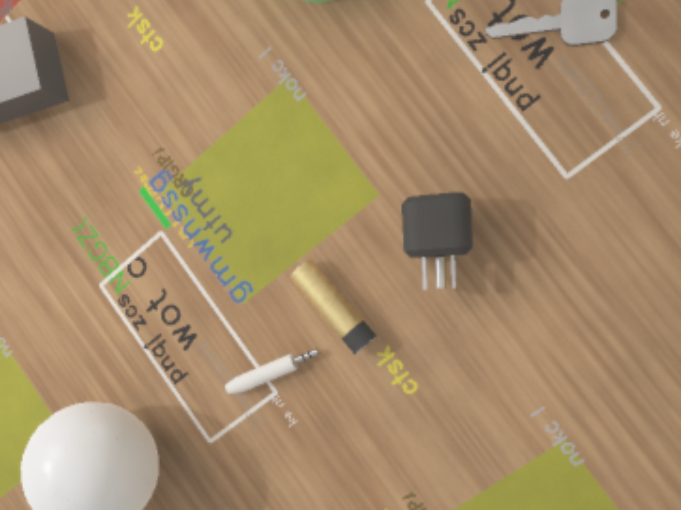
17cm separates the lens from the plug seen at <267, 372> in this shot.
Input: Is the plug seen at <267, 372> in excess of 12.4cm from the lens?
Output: Yes
